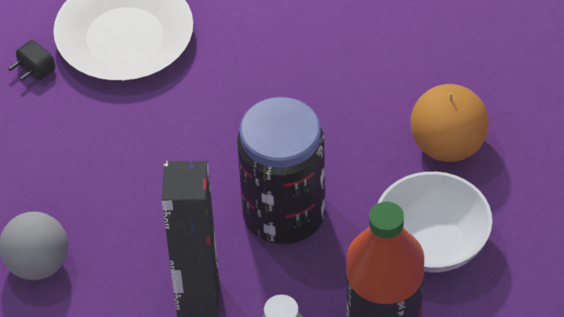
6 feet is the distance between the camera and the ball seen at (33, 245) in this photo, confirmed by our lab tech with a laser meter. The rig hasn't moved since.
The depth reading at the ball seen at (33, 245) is 6 feet.
